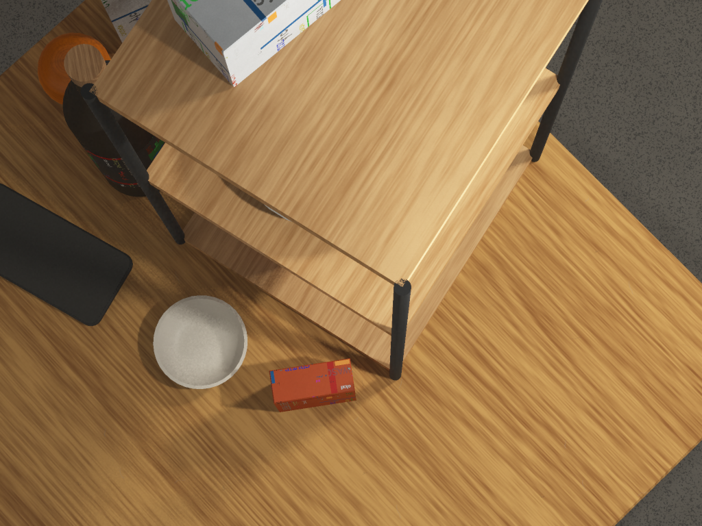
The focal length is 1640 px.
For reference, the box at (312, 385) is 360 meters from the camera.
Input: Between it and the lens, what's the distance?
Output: About 1.421 meters, going by the photo. Is 360 meters a typo?
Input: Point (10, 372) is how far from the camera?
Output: 1.515 meters
